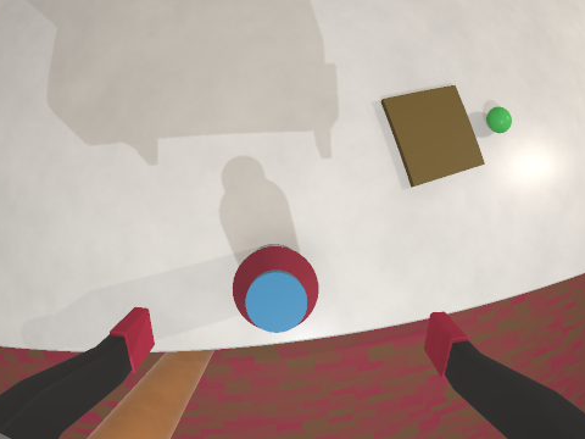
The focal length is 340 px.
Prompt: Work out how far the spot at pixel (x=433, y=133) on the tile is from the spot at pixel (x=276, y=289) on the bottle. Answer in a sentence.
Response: The distance from the spot at pixel (x=433, y=133) on the tile to the spot at pixel (x=276, y=289) on the bottle is 237 millimeters.

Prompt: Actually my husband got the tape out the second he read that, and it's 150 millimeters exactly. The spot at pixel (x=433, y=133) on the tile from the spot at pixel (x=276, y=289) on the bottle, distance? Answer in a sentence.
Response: The Euclidean distance from the spot at pixel (x=433, y=133) on the tile to the spot at pixel (x=276, y=289) on the bottle measures 150 millimeters.

